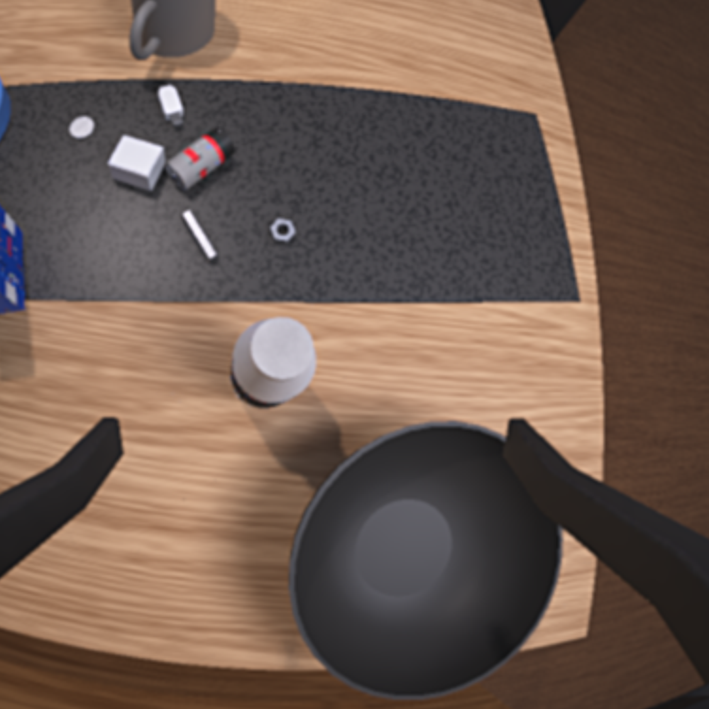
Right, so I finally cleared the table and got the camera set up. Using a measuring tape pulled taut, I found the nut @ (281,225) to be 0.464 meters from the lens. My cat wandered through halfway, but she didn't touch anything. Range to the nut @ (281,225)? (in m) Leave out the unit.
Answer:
0.464
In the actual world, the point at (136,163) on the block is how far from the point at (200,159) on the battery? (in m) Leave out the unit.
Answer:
0.061
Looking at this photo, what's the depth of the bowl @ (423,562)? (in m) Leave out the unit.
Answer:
0.448
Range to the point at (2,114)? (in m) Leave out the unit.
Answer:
0.395
